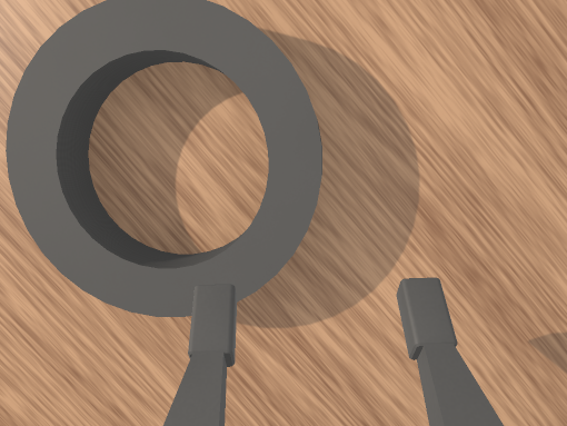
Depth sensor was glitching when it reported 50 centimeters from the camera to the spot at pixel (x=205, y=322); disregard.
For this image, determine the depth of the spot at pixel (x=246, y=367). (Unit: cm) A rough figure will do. 21 centimeters.
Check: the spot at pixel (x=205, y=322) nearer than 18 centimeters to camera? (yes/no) Yes.
